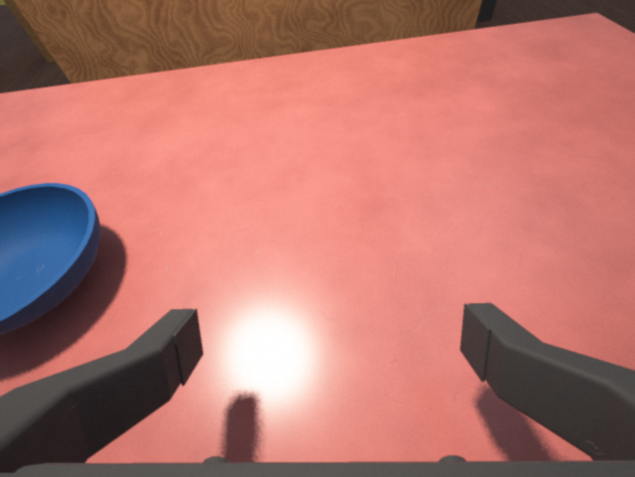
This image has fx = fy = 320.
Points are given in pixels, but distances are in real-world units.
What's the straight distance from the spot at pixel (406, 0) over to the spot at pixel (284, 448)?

0.65 m

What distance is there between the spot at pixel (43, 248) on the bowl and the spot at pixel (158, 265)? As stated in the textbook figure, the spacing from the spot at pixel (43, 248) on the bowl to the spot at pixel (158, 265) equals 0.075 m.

0.075 m

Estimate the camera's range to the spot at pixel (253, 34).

0.544 m

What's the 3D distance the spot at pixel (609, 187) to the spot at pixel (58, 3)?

0.722 m

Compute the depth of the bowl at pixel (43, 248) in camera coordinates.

0.19 m

